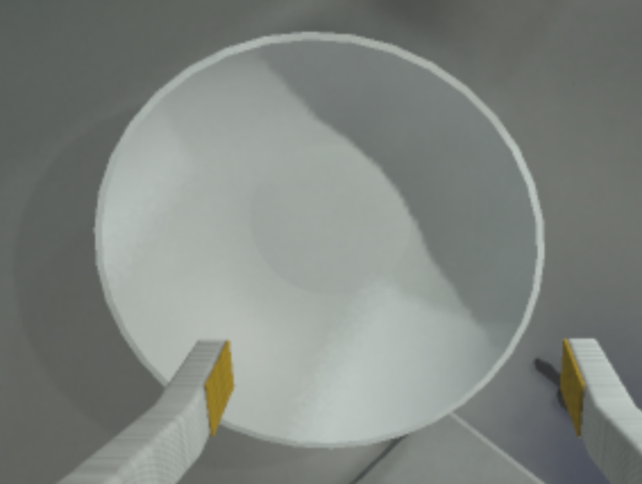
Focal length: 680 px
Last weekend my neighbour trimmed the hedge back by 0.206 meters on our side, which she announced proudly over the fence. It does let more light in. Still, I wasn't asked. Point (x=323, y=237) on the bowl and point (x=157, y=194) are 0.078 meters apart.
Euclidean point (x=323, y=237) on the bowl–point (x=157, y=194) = 0.078 meters
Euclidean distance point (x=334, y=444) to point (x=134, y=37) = 0.203 meters
